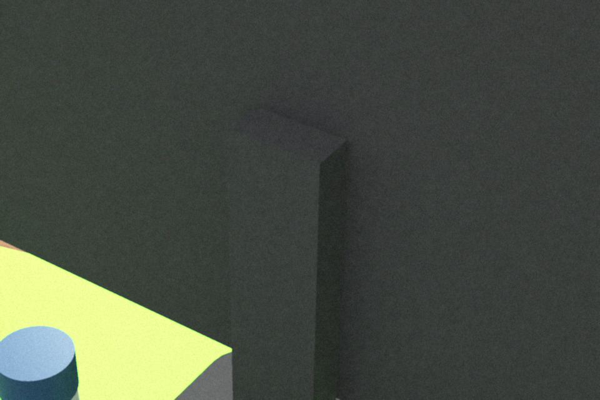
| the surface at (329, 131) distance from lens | 25.1 inches |
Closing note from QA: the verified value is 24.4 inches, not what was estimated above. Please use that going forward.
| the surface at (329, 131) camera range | 24.4 inches |
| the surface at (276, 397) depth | 27.8 inches |
